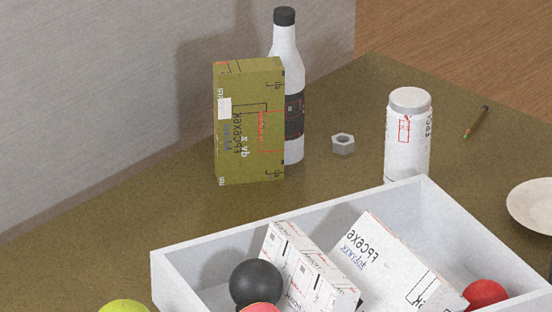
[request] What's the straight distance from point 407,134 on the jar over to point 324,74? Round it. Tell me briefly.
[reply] Around 0.5 m.
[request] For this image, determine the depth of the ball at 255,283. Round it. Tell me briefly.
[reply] About 2 m.
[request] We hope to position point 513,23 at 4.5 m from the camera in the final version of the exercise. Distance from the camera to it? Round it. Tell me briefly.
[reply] Looks like 4.2 m.
